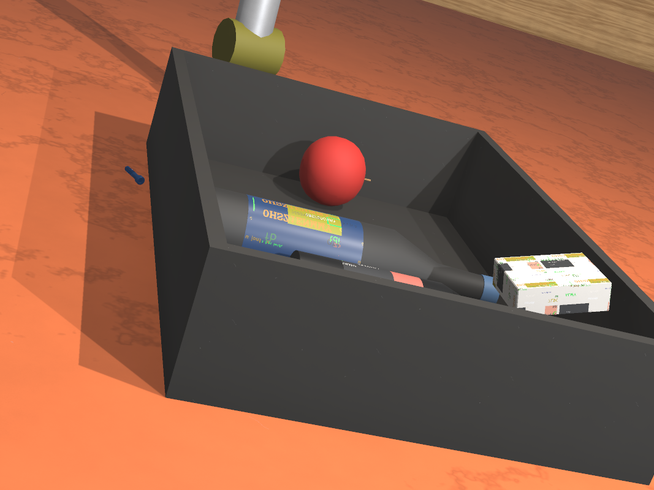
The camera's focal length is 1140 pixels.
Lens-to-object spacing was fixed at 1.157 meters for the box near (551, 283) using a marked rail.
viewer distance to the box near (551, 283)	1.157 meters
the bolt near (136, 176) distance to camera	1.46 meters
